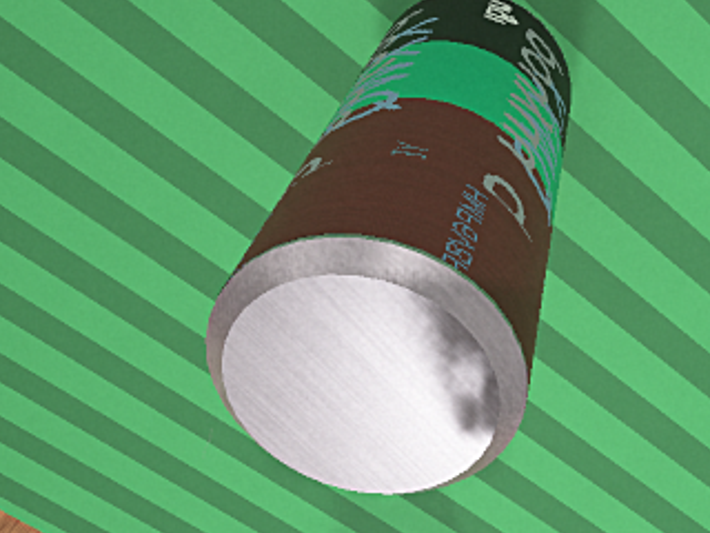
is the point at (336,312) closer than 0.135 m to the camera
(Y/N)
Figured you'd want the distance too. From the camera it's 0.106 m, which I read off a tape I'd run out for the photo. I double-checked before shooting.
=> Y
